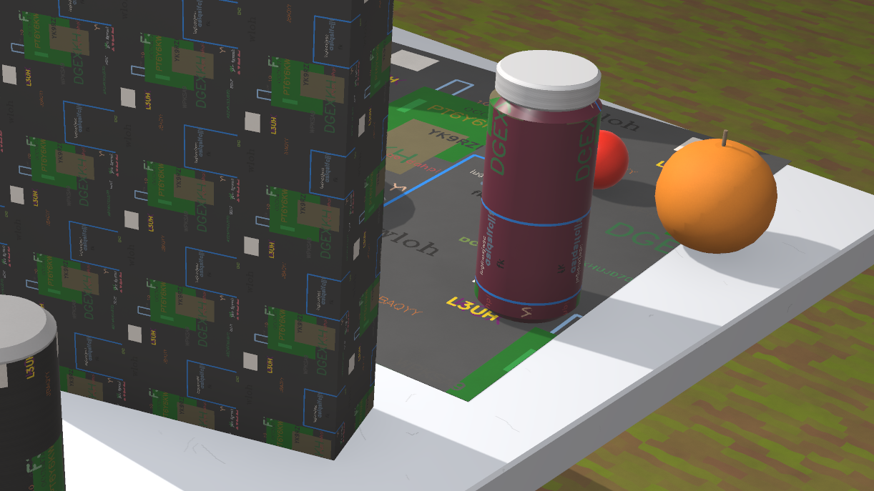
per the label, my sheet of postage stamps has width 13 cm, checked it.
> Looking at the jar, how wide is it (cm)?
6.1 centimetres.
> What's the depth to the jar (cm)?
92.8 centimetres.
